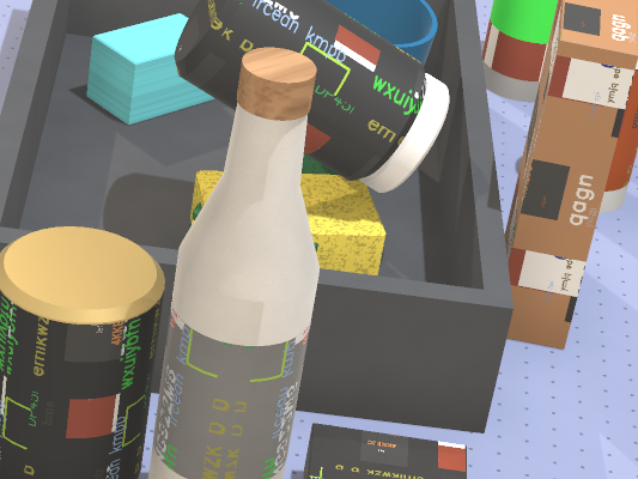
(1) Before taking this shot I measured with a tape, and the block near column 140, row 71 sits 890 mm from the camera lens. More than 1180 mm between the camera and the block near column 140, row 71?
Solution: nope
